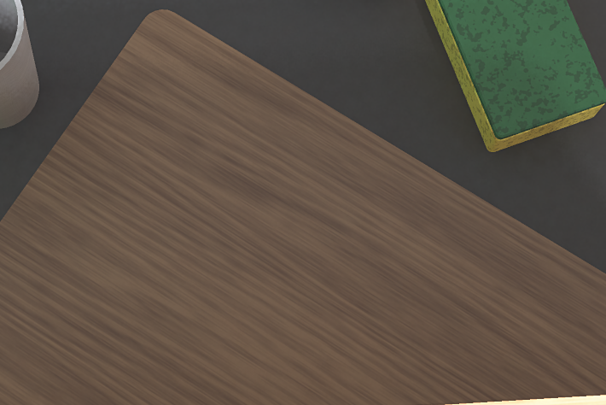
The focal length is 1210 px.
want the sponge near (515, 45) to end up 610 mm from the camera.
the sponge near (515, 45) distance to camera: 703 mm
